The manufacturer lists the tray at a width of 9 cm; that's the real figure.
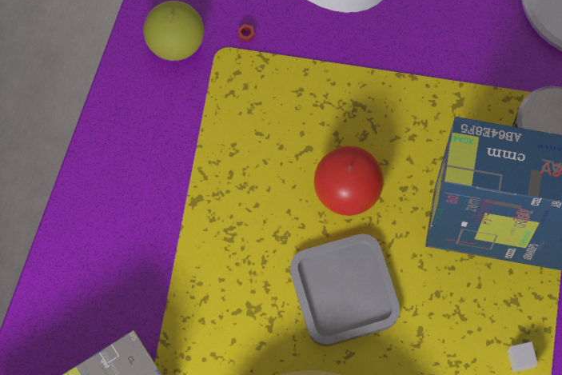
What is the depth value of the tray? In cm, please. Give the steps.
Actual size ≈ 9.0 cm, as given
Endpoints: (299, 303), (389, 276)
Size in pixels = √((389 − 299)² + (303 − 276)²) = 94 px
Focal length ≈ 1500 px
Depth = focal length × actual size / size in pixels = 1500 × 9.0 / 94 = 143.6 cm
